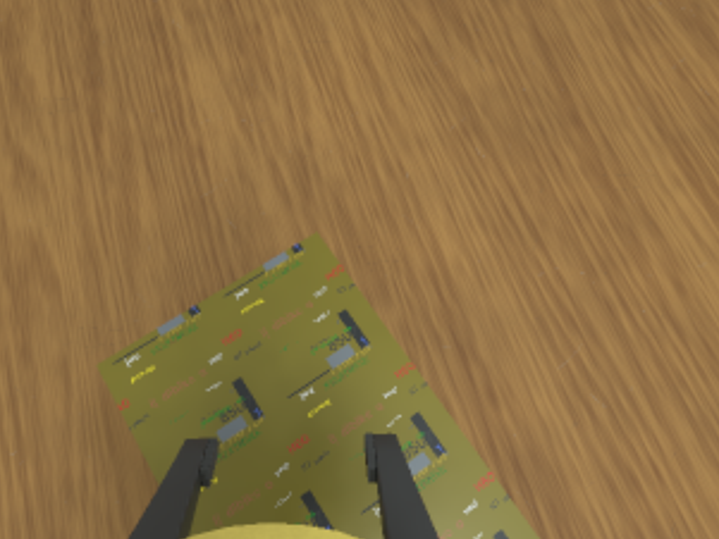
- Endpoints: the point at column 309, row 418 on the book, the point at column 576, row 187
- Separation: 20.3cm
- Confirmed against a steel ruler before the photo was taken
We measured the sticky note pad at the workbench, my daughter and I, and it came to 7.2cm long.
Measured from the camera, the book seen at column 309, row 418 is 27.1cm away.
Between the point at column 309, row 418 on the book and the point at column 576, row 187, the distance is 20.3cm.
